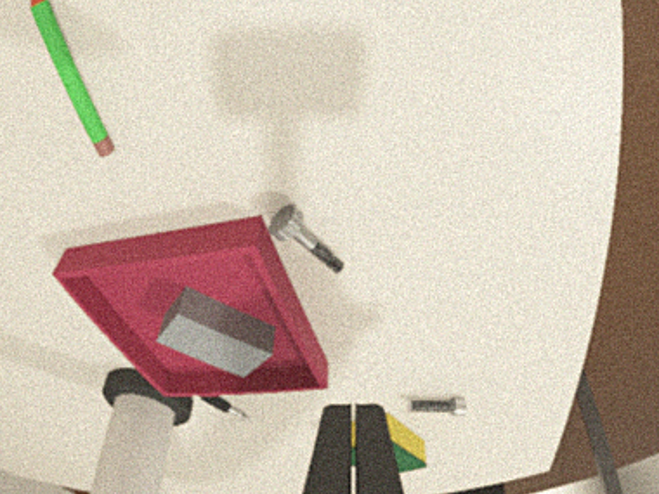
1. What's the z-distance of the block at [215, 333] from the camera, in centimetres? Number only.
28.1
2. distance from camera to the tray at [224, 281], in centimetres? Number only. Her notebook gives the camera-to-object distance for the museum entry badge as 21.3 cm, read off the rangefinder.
28
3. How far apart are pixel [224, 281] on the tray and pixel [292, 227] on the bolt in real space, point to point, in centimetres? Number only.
7.8
